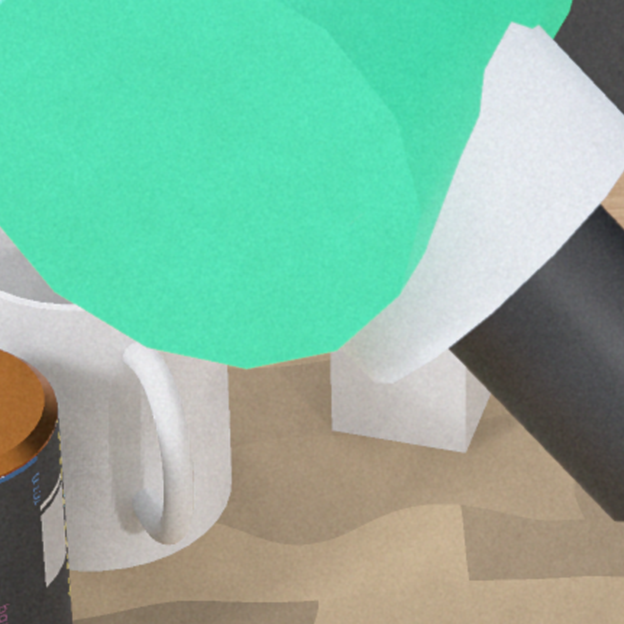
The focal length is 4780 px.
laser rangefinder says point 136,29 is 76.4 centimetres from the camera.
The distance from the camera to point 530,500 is 129.1 centimetres.
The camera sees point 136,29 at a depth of 76.4 centimetres.
